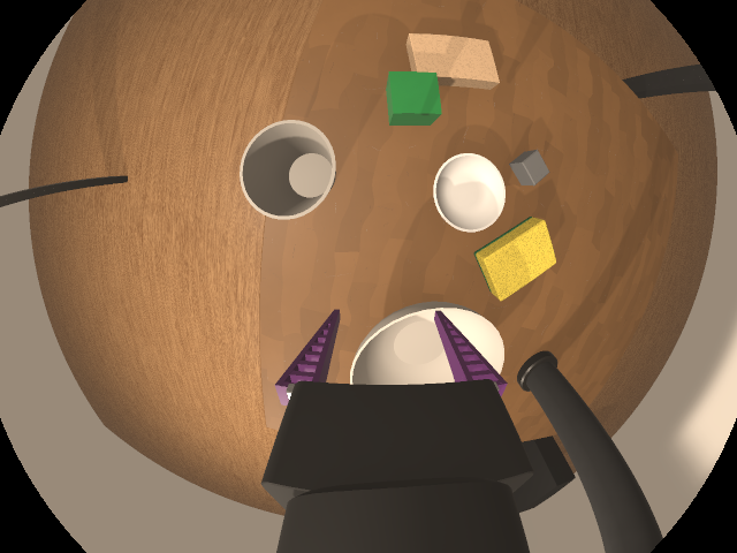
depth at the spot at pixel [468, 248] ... 30 cm
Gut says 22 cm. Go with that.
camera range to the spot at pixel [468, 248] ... 30 cm
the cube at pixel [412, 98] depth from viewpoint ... 20 cm
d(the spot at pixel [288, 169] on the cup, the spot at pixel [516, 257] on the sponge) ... 30 cm
